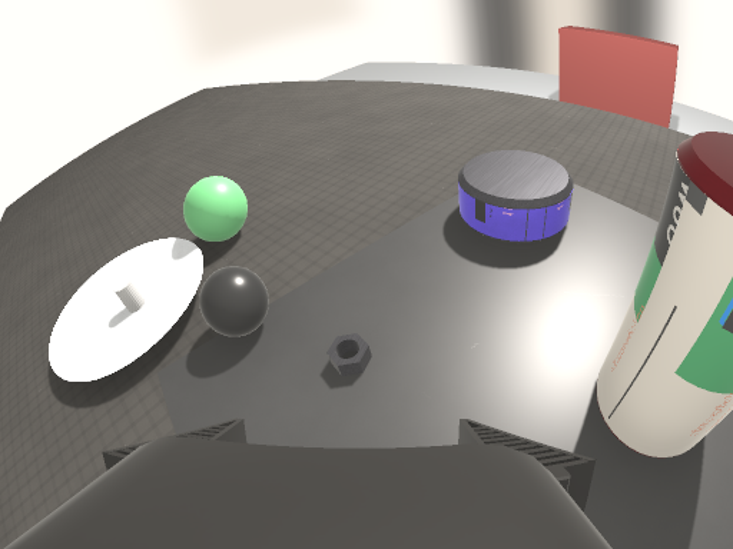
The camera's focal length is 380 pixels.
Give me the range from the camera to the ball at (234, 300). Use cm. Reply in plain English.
Measured from the camera, the ball at (234, 300) is 19.9 cm away.
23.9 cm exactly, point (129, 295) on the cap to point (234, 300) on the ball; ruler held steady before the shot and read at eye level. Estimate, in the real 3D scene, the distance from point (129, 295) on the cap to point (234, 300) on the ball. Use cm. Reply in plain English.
Straight-line distance, point (129, 295) on the cap to point (234, 300) on the ball: 23.9 cm.
